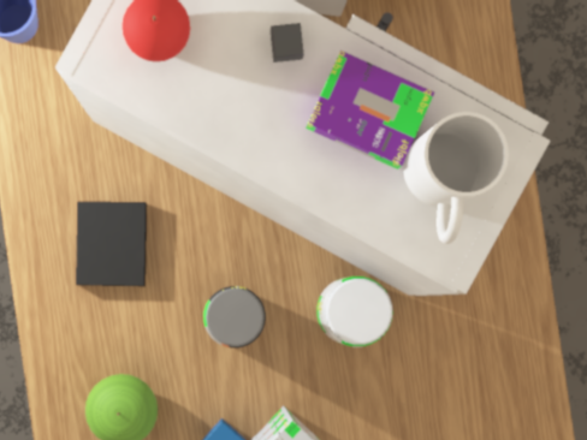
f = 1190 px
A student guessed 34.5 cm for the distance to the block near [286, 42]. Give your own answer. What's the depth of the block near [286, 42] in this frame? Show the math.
Real size ≈ 2.7 cm
Edge pixels: (272, 44), (302, 41)
Size in pixels = √((302 − 272)² + (44 − 41)²) = 30 px
Depth = focal length × real size / size in pixels = 1190 × 2.7 / 30 = 107.1 cm
